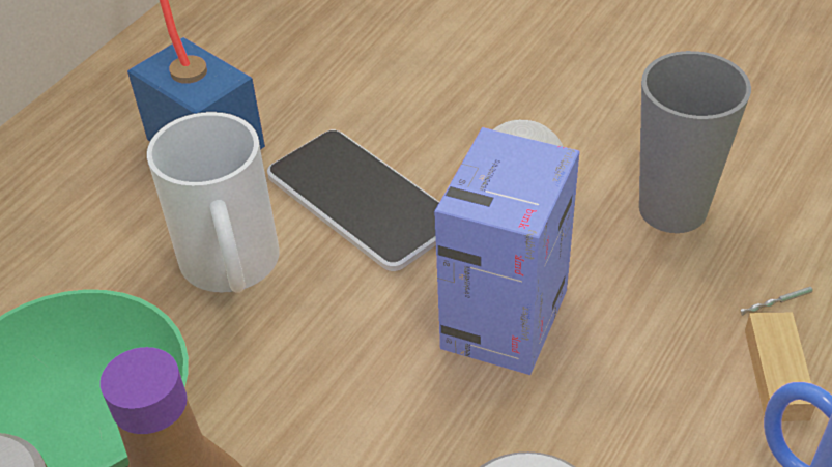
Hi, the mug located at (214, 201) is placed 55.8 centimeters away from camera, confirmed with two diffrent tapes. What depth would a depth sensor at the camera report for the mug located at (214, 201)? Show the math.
Depth ≈ 55.8 cm (as stated)
There's nothing to calculate: the depth is 55.8 cm.
